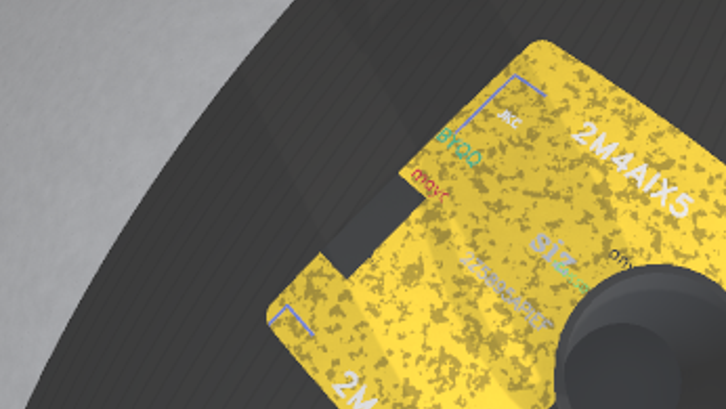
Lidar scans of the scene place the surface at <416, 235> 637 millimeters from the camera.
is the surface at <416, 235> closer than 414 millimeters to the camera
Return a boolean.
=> false
